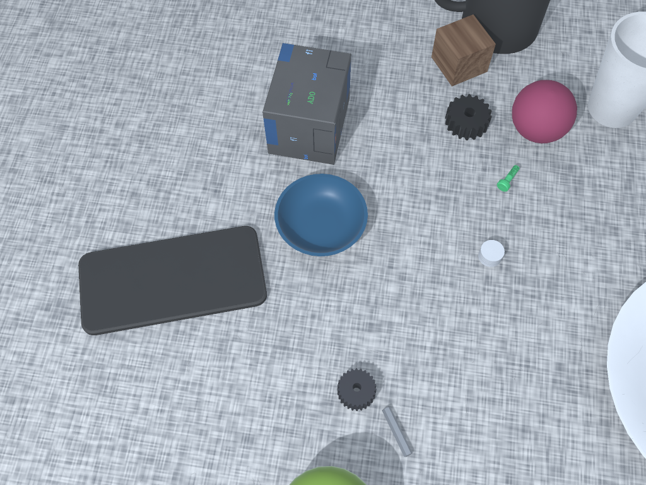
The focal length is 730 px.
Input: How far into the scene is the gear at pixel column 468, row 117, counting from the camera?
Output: 679 millimeters.
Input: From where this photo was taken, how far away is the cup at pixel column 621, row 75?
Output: 624 millimeters.
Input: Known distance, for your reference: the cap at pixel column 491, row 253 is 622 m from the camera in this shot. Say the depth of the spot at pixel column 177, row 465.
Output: 559 millimeters.
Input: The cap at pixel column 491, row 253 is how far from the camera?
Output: About 622 millimeters, going by the photo. Is 622 m a typo?
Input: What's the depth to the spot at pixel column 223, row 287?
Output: 614 millimeters.
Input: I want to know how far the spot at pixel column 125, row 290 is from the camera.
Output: 614 millimeters.
